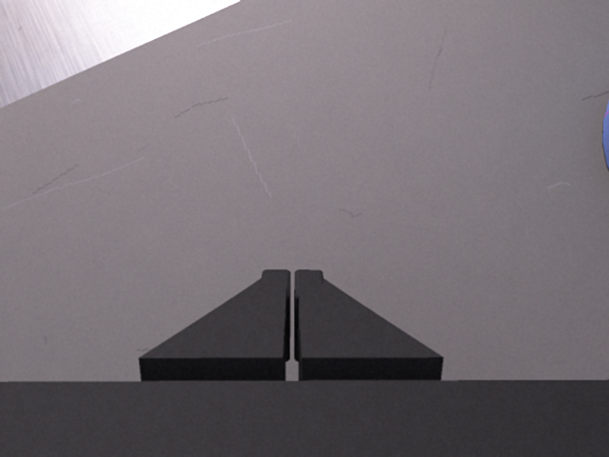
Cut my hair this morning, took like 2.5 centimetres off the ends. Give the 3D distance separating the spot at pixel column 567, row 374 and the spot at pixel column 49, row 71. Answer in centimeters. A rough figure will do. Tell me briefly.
23 centimetres
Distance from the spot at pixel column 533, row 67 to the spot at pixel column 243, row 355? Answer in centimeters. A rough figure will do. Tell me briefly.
Roughly 14 centimetres in a straight line.
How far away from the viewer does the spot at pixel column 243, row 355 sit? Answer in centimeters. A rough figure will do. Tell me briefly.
Around 9 centimetres.
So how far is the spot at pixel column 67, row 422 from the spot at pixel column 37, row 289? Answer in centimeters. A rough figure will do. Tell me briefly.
Around 13 centimetres.
